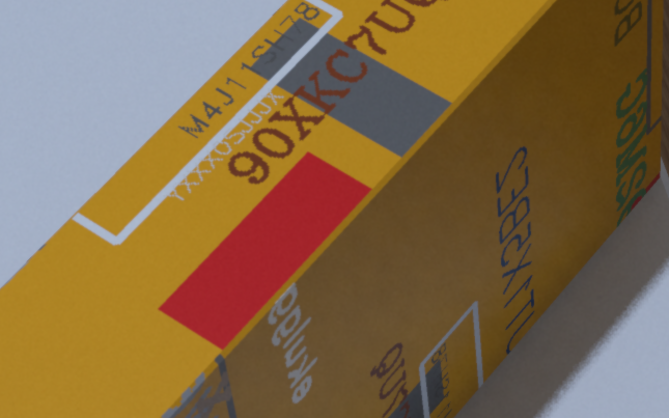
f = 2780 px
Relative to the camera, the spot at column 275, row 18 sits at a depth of 47.1 cm.
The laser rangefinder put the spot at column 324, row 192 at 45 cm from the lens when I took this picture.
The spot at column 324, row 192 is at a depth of 45 cm.
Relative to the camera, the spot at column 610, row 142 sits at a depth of 52.3 cm.
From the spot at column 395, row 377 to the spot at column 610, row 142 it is 6.6 cm.
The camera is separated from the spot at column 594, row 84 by 50.3 cm.
